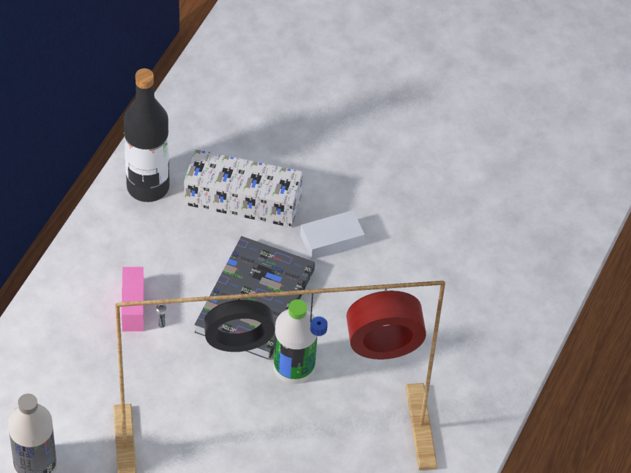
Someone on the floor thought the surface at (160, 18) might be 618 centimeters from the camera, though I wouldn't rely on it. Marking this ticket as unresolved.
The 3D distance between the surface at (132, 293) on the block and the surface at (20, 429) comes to 38 centimeters.
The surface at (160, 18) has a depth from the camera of 503 centimeters.
